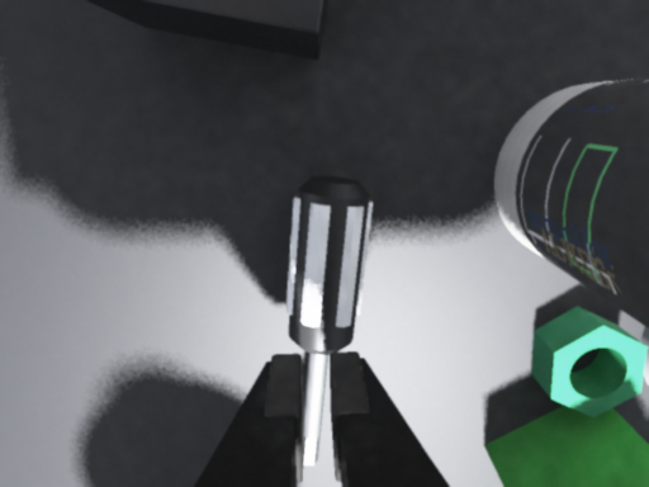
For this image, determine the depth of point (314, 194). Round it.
0.11 metres
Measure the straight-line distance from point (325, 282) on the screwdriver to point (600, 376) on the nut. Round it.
0.09 metres
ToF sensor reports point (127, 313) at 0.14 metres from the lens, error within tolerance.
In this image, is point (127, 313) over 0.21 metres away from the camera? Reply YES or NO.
NO
